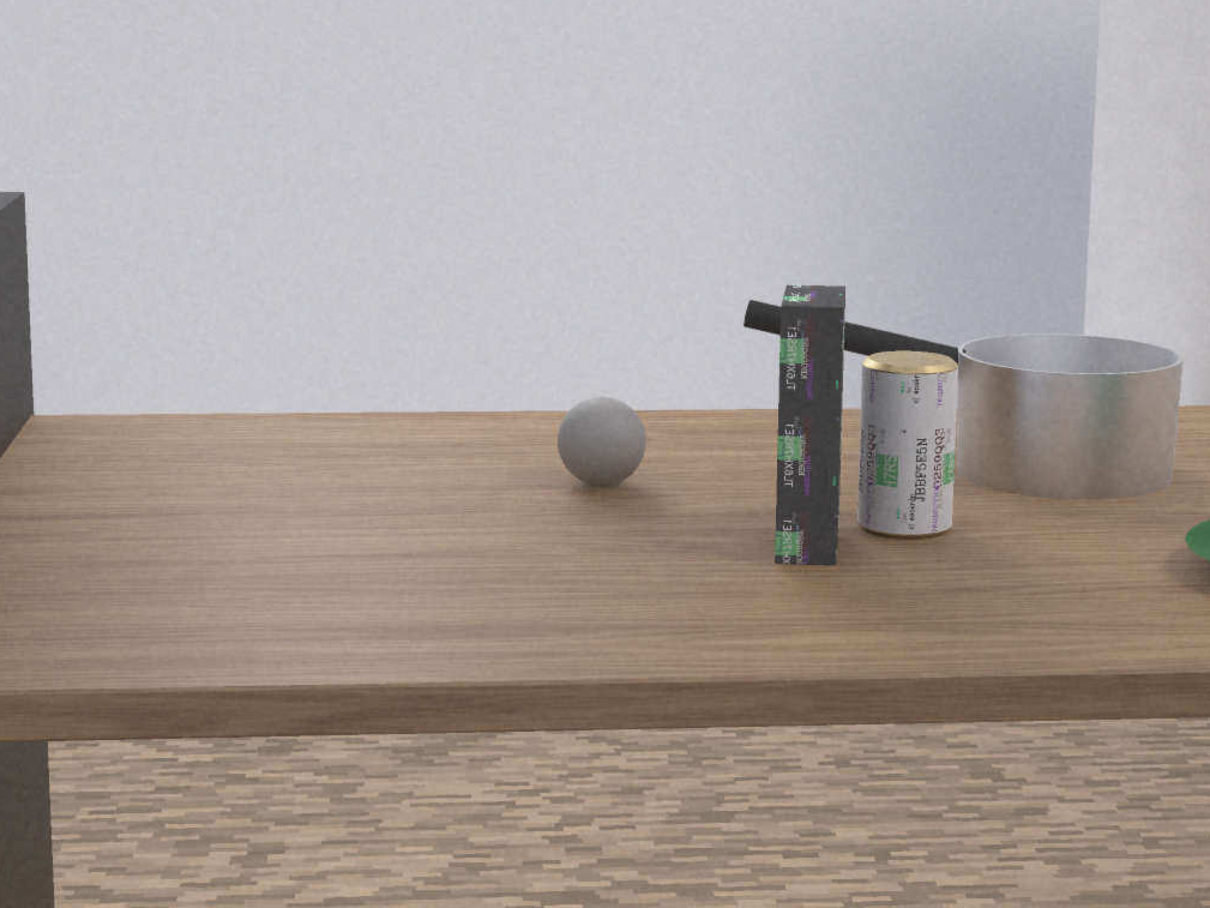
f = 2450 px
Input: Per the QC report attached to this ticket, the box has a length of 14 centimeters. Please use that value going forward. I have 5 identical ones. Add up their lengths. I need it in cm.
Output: 70 centimeters.
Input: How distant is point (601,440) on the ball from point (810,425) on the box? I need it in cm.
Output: Roughly 18 centimeters.
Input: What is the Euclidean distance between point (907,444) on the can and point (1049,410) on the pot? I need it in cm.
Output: Roughly 13 centimeters.
